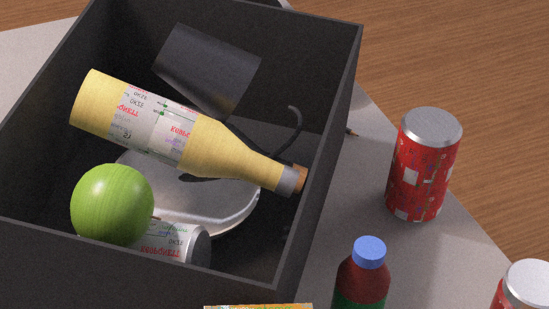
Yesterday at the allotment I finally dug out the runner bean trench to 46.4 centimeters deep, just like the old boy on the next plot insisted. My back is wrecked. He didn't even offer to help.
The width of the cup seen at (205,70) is 9.5 centimeters.
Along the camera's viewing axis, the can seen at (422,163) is 101.6 centimeters out.
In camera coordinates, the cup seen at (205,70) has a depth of 97.4 centimeters.
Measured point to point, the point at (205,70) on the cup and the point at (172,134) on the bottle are 8.5 centimeters apart.
